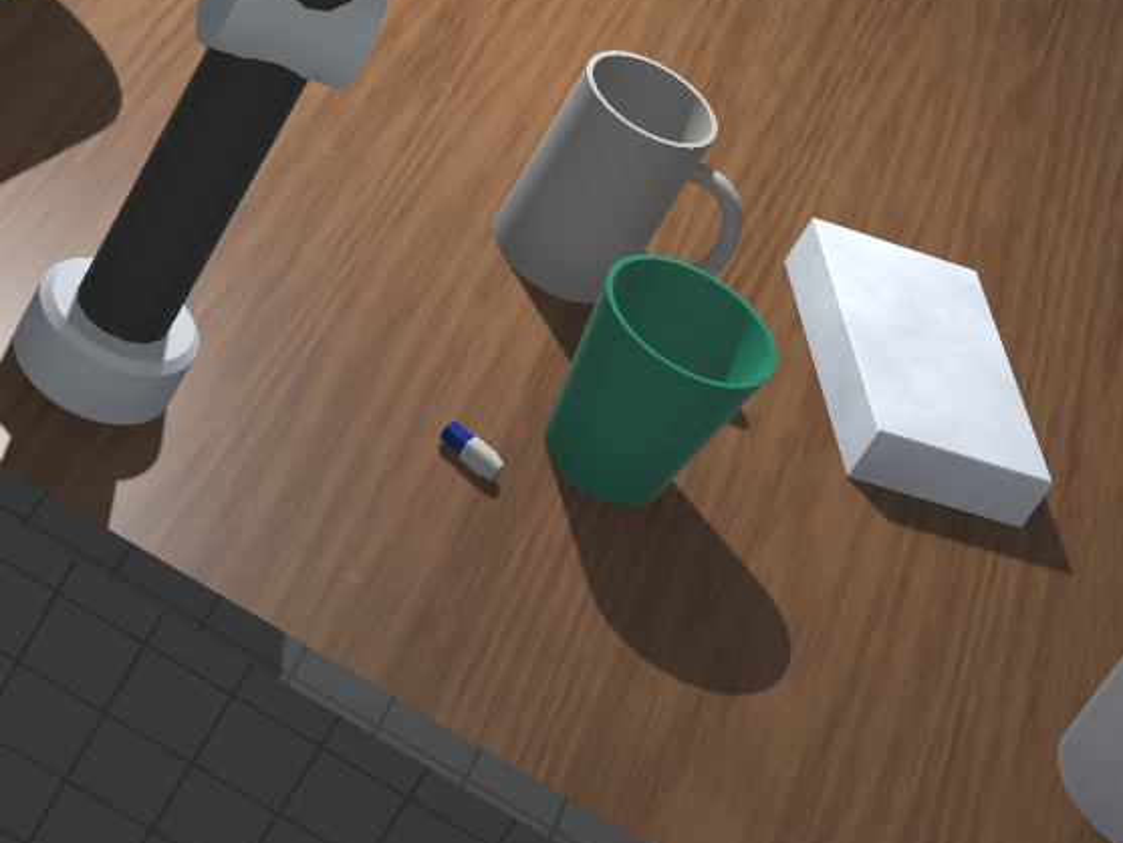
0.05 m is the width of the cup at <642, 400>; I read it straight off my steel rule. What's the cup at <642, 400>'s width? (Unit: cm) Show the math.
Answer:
Real size = 5.0 cm (from the question)
So the width is 5.0 cm.
